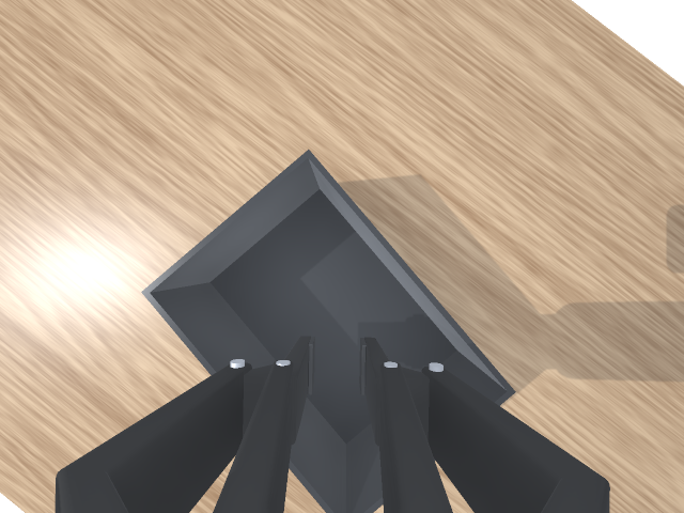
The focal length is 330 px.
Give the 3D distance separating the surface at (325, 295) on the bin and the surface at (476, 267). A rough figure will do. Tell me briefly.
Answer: Looks like 9 centimeters.
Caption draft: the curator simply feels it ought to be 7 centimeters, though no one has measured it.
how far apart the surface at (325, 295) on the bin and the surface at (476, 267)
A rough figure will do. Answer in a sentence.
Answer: The distance is about 9 centimeters.
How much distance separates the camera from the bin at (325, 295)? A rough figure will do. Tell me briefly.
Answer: 19 centimeters, roughly.
